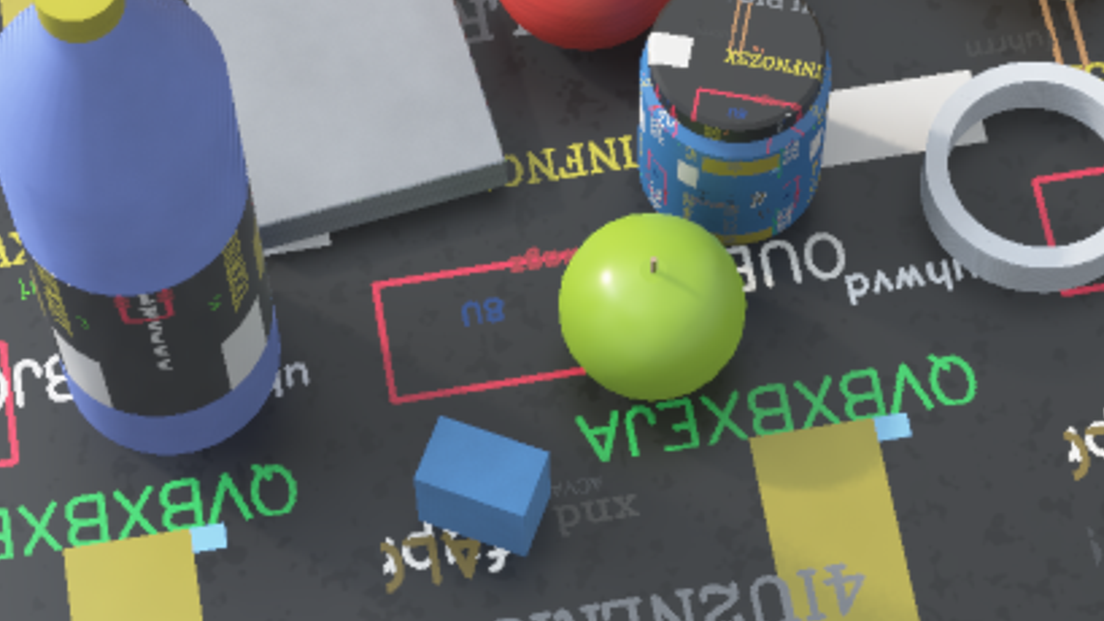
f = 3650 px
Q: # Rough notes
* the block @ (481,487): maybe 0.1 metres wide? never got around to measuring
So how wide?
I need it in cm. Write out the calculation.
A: Depth ≈ 141.2 cm
Endpoints: (422, 465), (544, 507)
Apparent span = √((544 − 422)² + (507 − 465)²) = 129 px
Actual span = depth × apparent span / focal length = 141.2 × 129 / 3650 = 5.0 cm
